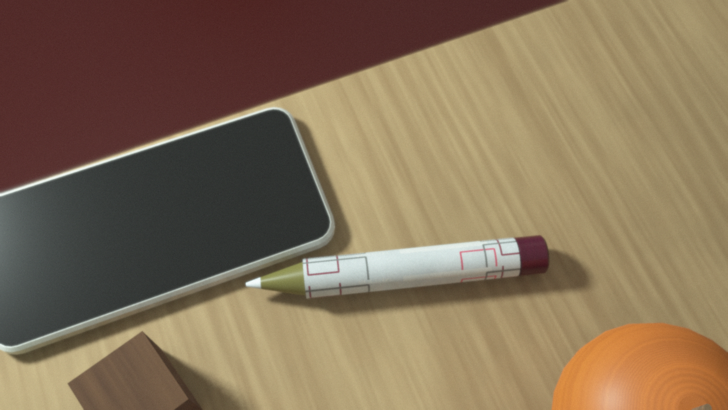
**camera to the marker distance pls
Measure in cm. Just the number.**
32.6

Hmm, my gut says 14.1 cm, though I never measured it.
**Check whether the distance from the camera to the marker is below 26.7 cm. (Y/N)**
N

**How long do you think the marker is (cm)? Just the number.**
13.2

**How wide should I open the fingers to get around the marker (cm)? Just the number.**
1.7

